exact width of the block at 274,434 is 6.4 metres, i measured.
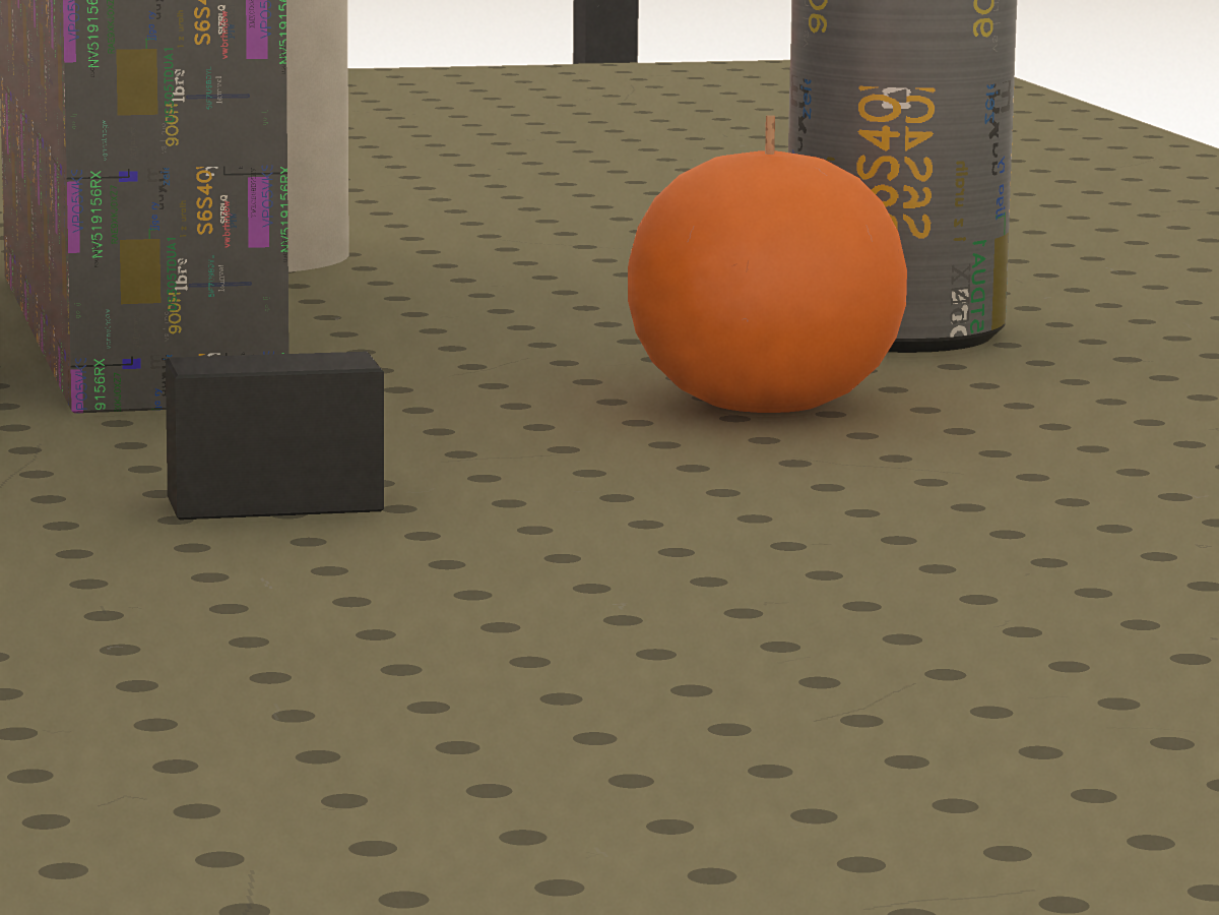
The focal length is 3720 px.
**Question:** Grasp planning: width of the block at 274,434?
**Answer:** Roughly 0.051 metres. The 6.4 metres figure must have the wrong number or unit.

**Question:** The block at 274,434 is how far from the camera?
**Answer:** 0.88 metres, roughly.

